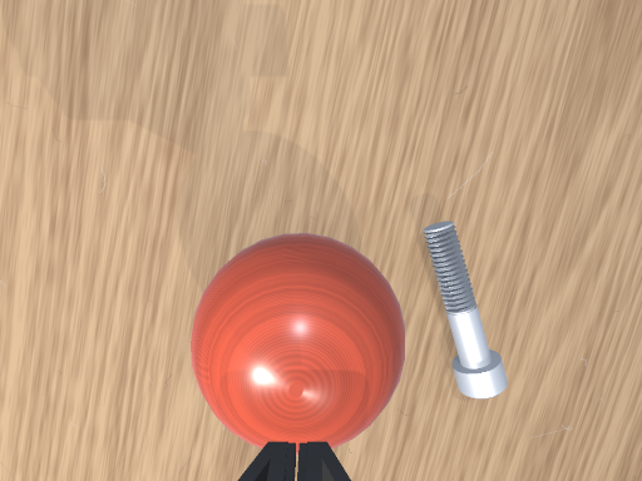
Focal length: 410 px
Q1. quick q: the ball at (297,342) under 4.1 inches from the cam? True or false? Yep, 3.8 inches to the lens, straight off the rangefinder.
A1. true

